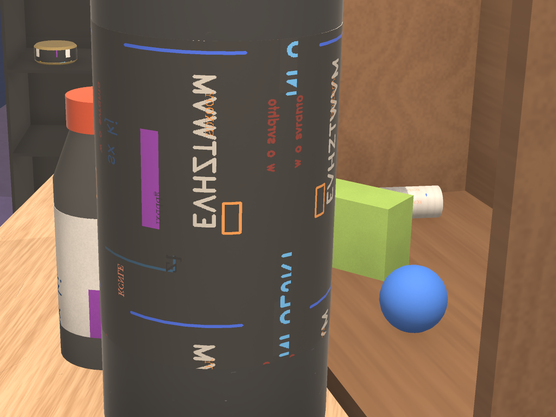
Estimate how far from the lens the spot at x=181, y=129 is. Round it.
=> ~35 cm.
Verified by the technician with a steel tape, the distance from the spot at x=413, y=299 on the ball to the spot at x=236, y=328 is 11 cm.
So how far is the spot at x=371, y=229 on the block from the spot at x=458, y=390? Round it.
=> ~12 cm.
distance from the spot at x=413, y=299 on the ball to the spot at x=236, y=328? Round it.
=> 11 cm.
